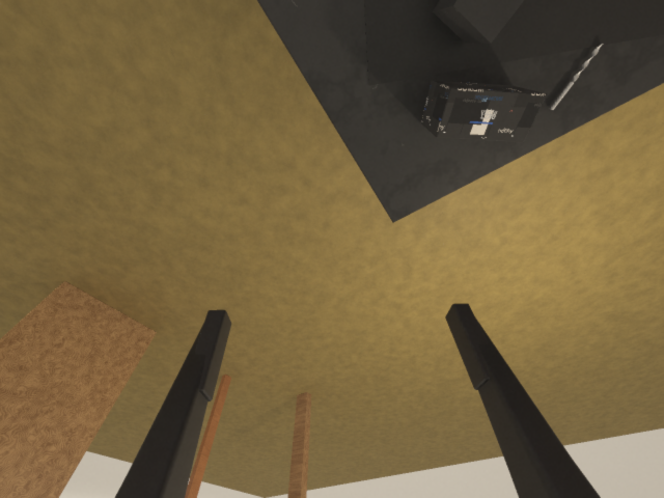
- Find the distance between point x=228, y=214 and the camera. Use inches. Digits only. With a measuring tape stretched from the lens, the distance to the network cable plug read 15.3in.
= 46.2
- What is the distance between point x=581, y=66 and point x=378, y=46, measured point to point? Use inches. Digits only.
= 8.3
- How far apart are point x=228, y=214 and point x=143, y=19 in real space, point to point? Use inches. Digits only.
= 25.8
